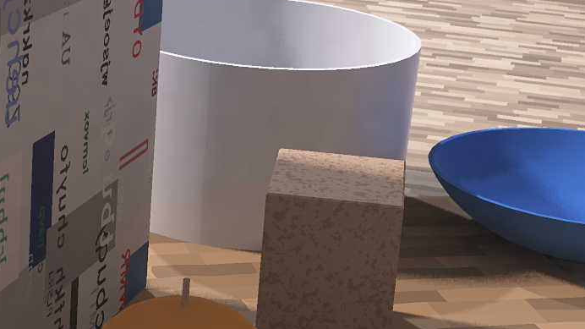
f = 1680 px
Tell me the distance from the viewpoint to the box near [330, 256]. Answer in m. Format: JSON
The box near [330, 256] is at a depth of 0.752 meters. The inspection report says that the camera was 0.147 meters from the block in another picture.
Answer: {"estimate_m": 0.752}
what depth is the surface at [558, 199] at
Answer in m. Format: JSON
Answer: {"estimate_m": 1.012}
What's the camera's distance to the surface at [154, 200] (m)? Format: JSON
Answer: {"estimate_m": 0.907}
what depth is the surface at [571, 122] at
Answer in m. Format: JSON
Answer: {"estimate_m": 1.205}
